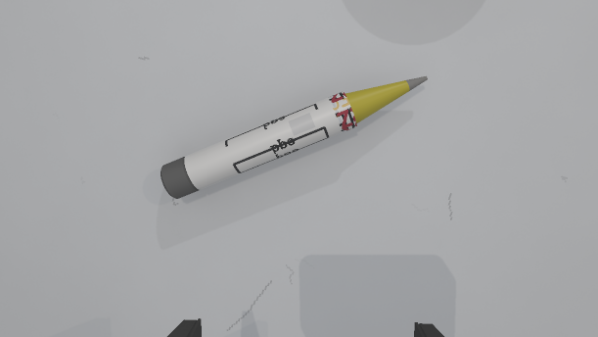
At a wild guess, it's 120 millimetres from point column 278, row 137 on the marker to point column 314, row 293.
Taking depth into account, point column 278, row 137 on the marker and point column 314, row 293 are 73 millimetres apart.
